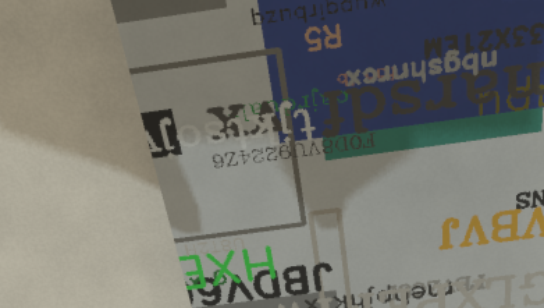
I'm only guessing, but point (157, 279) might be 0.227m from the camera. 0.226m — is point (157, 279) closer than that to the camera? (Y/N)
Y
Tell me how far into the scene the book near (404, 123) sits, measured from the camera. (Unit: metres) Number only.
0.136
